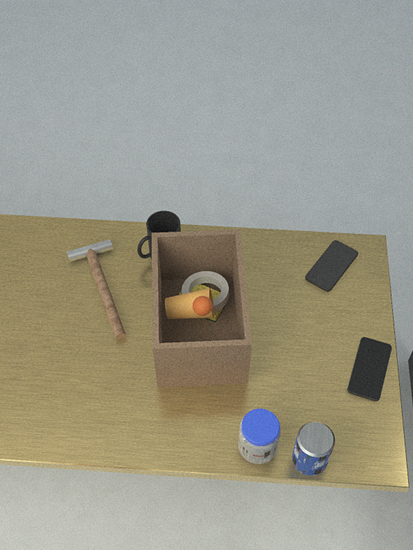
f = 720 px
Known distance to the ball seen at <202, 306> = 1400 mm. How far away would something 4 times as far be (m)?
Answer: 5.6 m
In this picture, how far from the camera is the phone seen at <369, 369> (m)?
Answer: 1.47 m
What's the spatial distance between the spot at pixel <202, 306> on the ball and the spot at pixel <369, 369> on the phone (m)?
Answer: 0.37 m
